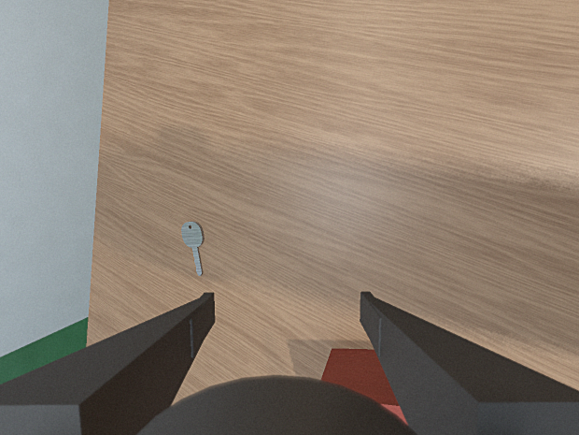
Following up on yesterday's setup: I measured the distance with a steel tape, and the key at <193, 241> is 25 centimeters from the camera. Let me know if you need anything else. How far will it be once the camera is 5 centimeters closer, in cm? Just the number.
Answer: 20
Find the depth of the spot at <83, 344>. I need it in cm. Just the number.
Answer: 173.2
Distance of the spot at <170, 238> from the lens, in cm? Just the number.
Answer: 26.7
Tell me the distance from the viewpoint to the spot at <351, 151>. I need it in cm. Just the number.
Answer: 17.7
